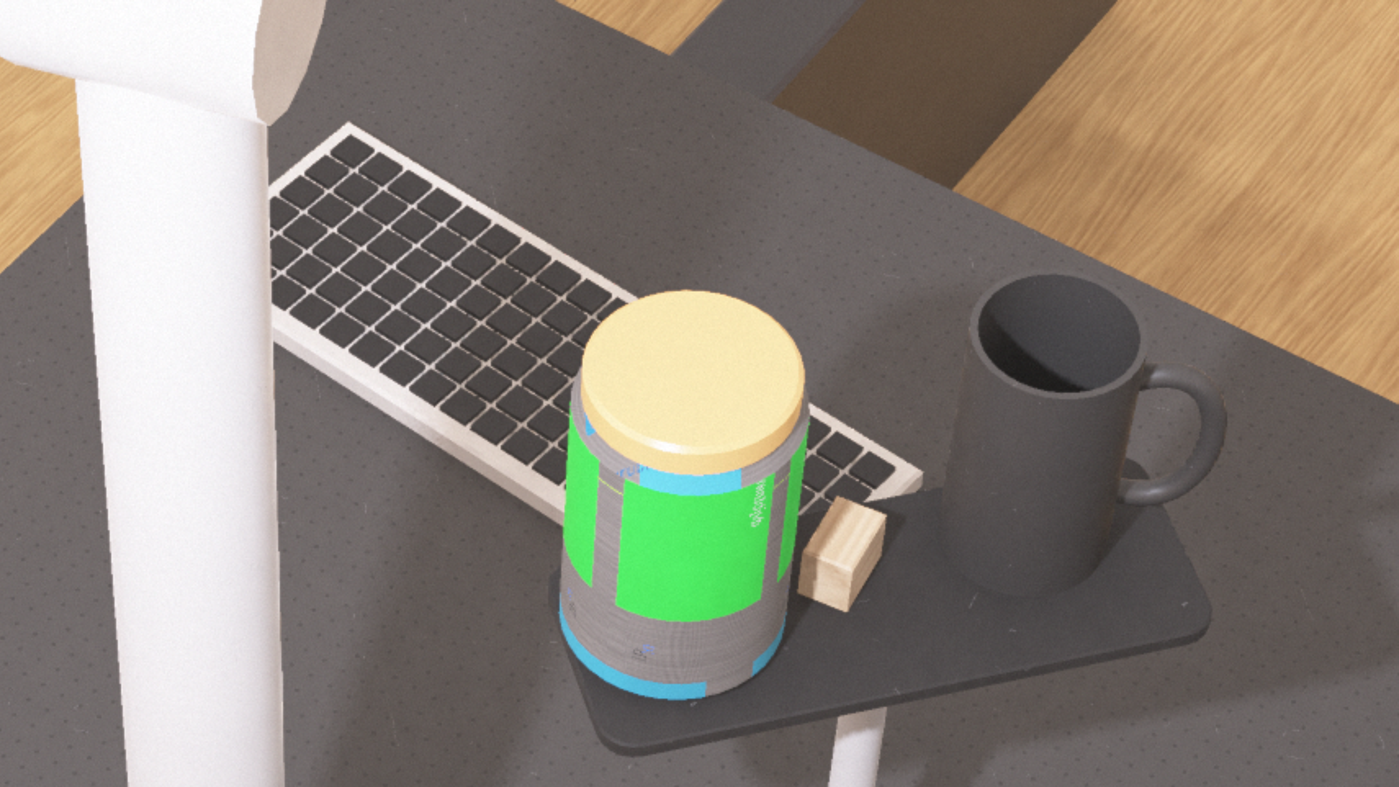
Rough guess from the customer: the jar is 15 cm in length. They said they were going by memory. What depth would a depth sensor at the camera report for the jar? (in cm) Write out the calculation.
Physical size ≈ 15.8 cm
Edge pixels: (668, 697), (699, 292)
Size in pixels = √((699 − 668)² + (697 − 292)²) = 406 px
Focal length ≈ 4340 px
Distance from the camera = focal length × physical size / size in pixels = 4340 × 15.8 / 406 = 168.9 cm
